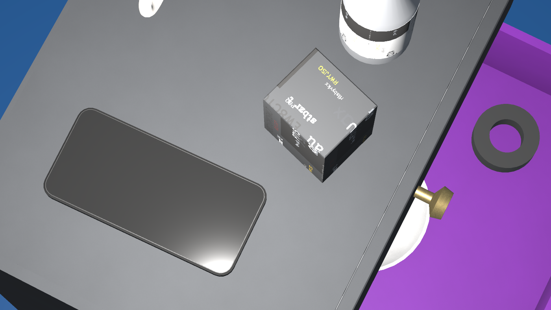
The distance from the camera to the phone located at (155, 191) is 1.27 m.
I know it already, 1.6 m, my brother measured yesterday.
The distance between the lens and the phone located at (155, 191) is 1.6 m.
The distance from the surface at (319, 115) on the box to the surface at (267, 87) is 0.13 m.
